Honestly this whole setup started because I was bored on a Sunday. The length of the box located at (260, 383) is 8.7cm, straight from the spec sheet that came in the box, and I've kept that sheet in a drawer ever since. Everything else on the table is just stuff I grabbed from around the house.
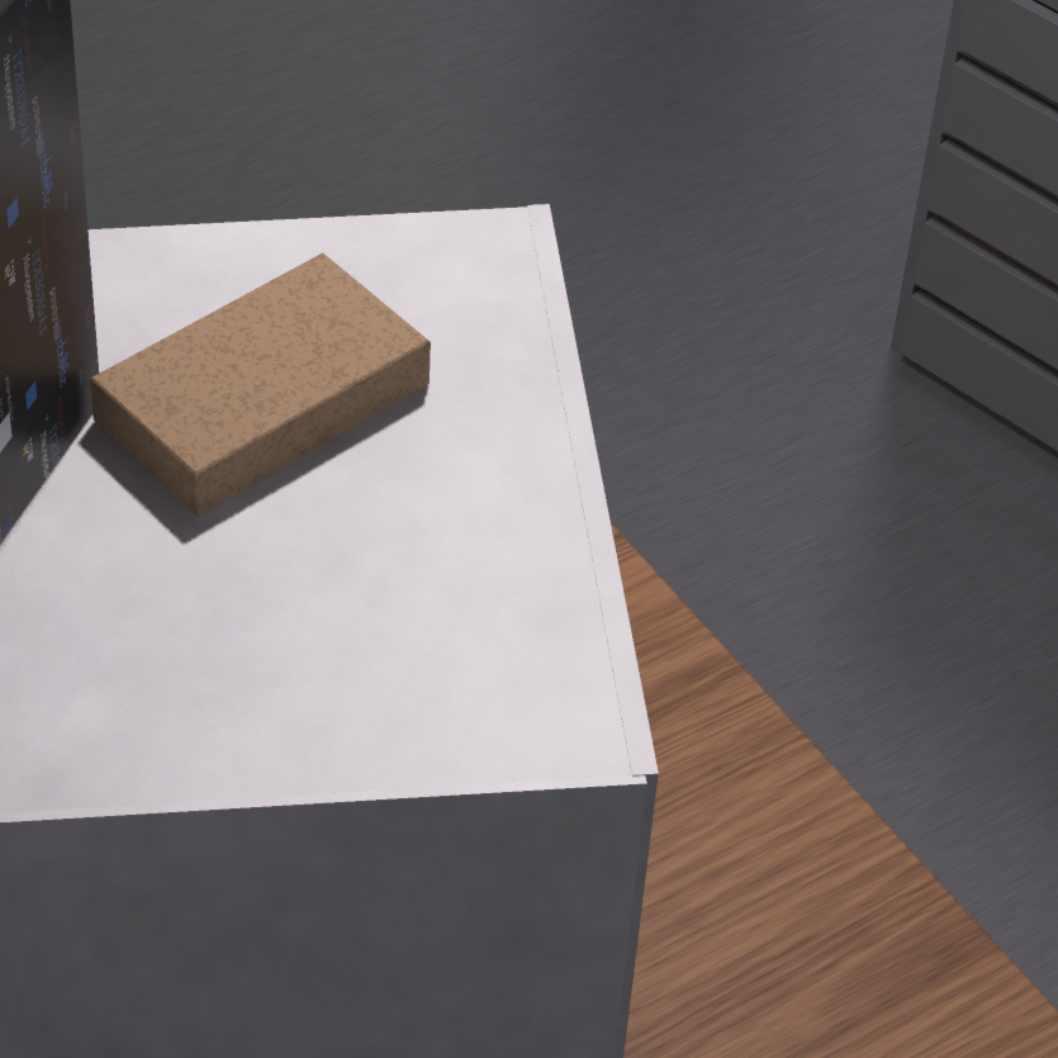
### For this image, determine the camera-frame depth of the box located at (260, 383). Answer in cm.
85.9 cm

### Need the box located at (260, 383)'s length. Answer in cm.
8.7 cm

